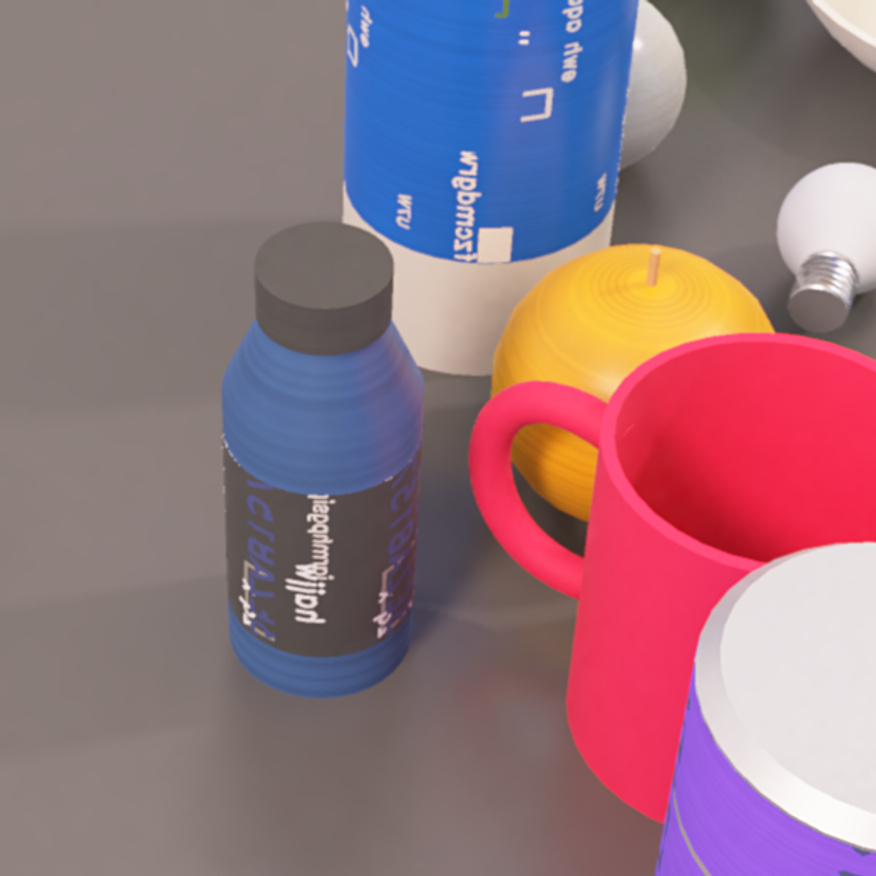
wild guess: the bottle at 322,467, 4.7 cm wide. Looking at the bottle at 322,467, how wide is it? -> Approximately 4.4 cm
